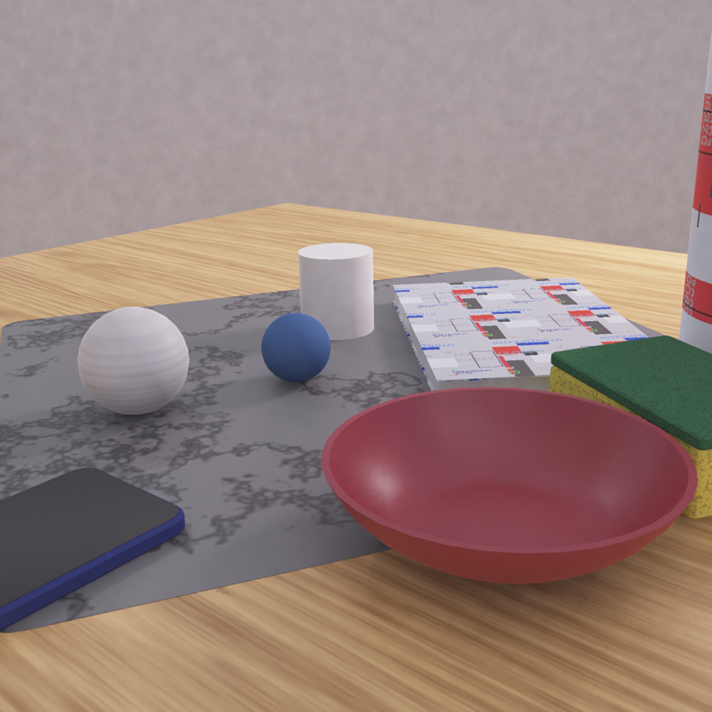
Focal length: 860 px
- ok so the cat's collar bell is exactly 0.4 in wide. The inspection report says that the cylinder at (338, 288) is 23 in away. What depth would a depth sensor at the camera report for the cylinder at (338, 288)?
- It's 23 in.
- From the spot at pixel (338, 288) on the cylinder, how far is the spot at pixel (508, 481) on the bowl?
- I get 9.3 in.
